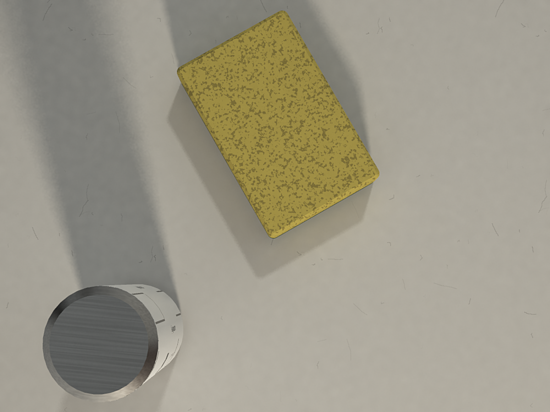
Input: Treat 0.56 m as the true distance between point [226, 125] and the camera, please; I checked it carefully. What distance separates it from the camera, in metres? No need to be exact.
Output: 0.56
